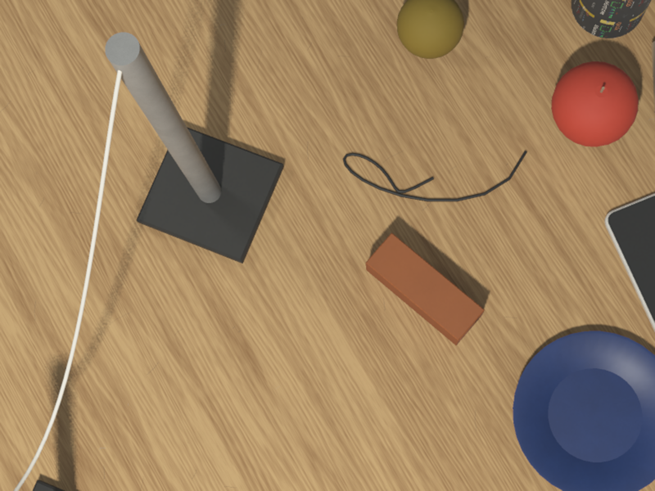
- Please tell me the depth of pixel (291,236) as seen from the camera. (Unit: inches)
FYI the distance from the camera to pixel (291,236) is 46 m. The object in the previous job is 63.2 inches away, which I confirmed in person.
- About 46.3 inches, going by the photo. Is 46 m a typo?
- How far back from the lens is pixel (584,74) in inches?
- about 44.1 inches
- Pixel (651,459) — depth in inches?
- about 43.4 inches
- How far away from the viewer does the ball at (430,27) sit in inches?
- about 45.1 inches
